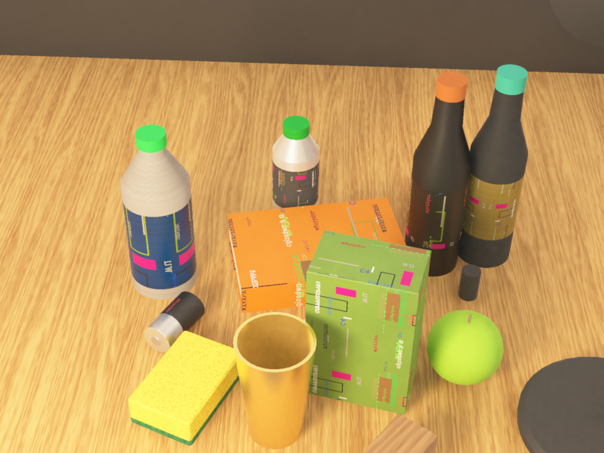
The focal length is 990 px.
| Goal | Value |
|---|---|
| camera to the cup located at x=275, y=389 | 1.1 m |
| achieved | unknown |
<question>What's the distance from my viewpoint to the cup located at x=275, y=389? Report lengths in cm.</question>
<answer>84 cm</answer>
